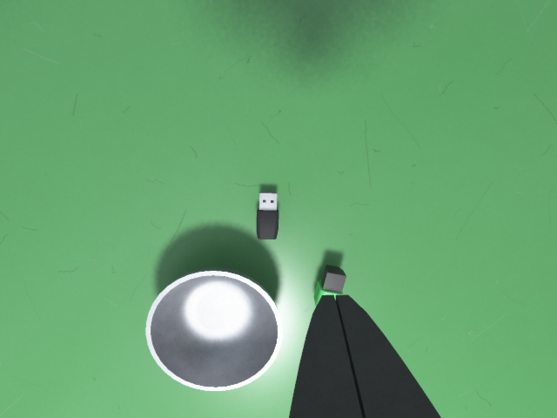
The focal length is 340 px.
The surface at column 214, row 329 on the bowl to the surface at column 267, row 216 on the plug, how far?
Measured in 3D, the distance from the surface at column 214, row 329 on the bowl to the surface at column 267, row 216 on the plug is 96 millimetres.
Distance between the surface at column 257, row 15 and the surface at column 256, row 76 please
From the surface at column 257, row 15 to the surface at column 256, row 76 it is 35 millimetres.
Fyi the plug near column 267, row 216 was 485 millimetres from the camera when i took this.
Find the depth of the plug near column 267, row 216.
The camera sees the plug near column 267, row 216 at a depth of 485 millimetres.
